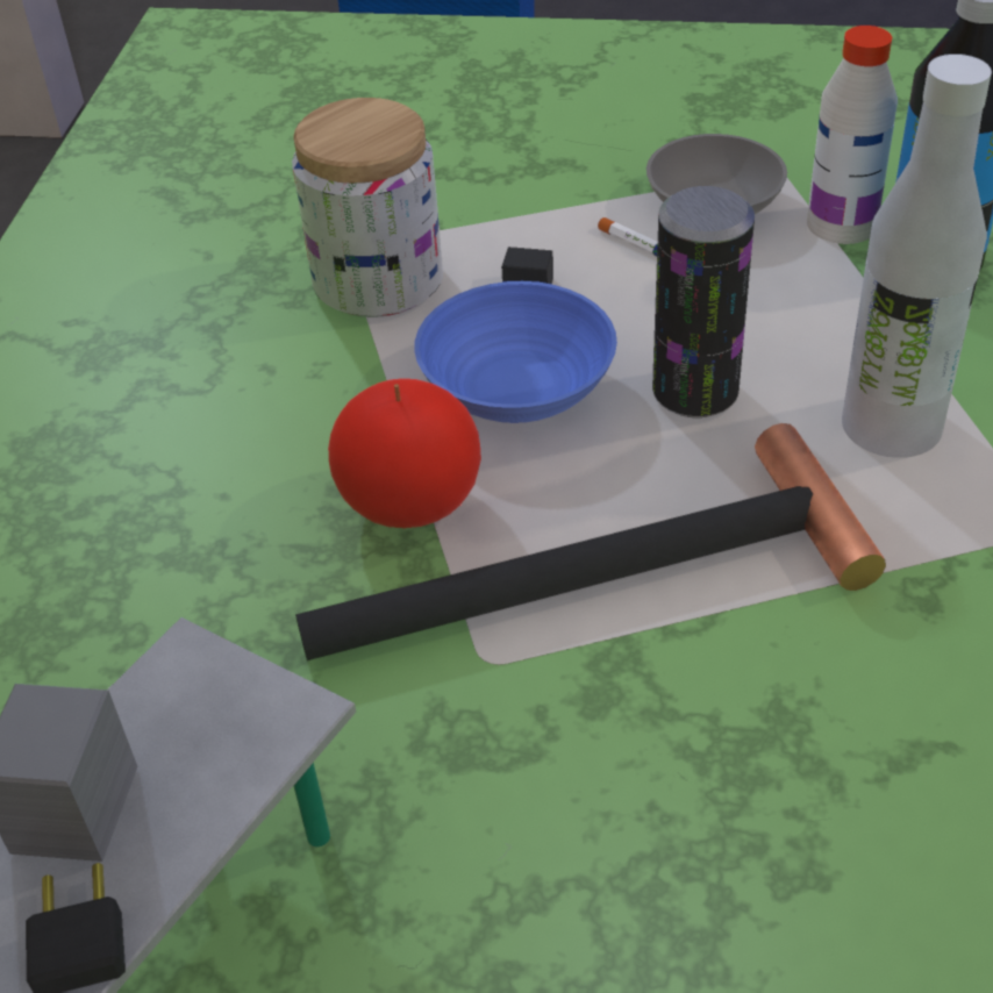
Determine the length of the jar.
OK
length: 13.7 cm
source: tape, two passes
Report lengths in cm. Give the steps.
Actual span ~ 13.7 cm (your figure)
There's nothing to calculate: the length is 13.7 cm.
